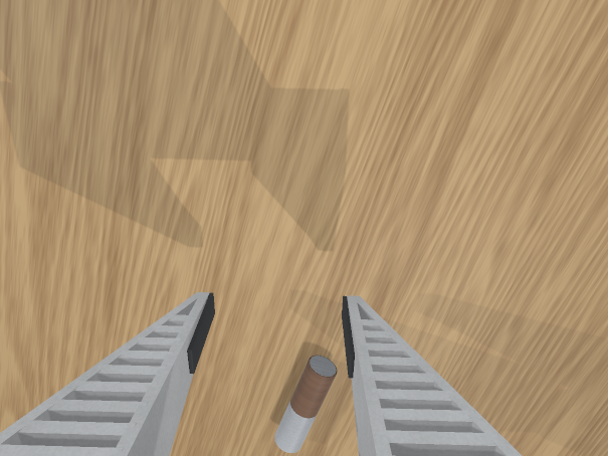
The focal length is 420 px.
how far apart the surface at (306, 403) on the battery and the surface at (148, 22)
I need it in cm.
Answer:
16.9 cm.
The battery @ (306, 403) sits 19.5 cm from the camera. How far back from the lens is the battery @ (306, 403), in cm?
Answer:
19.5 cm.
